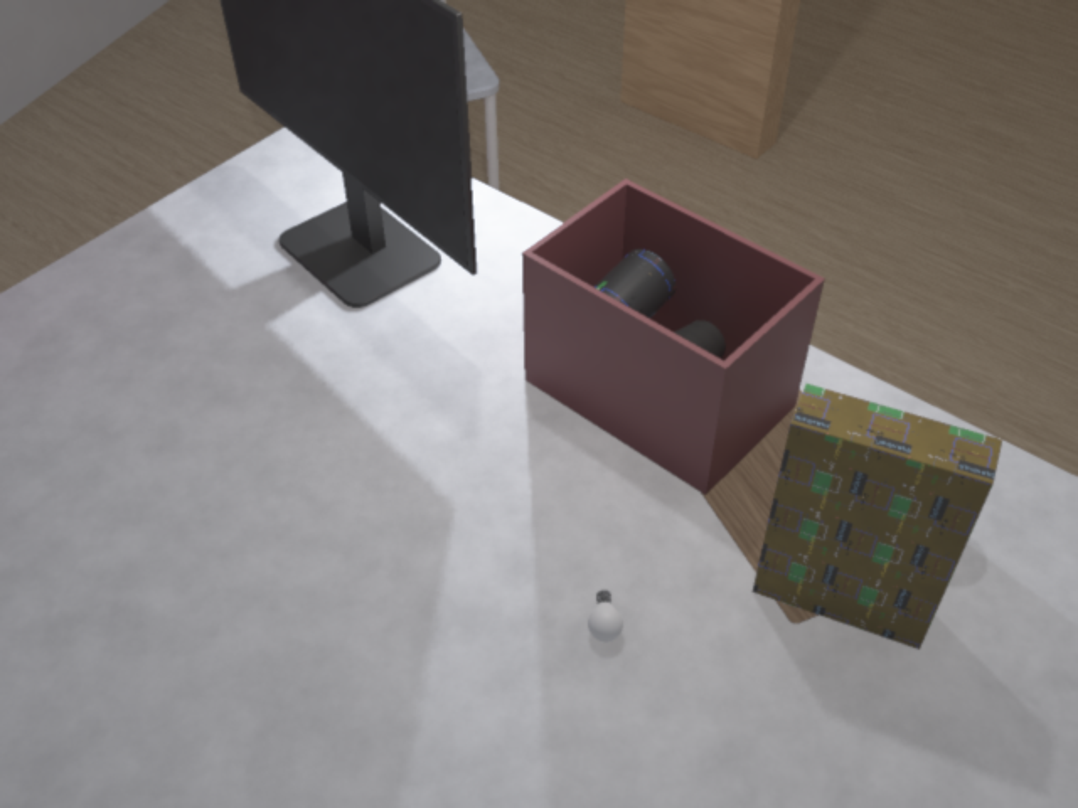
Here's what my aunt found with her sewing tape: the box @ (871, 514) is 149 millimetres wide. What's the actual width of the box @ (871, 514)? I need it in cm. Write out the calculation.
True size = 14.9 cm (as stated)
So the width is 14.9 cm.
